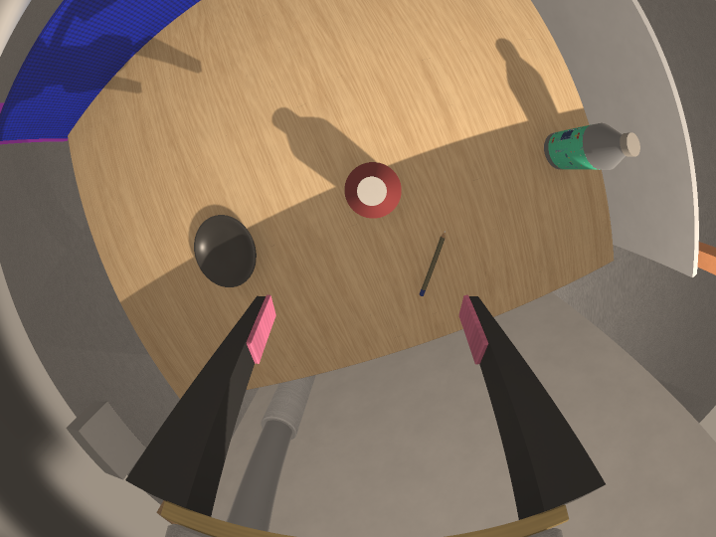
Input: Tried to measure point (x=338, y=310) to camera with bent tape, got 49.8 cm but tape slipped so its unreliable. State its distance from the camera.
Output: The z-distance from the camera to point (x=338, y=310) is 48.6 cm.
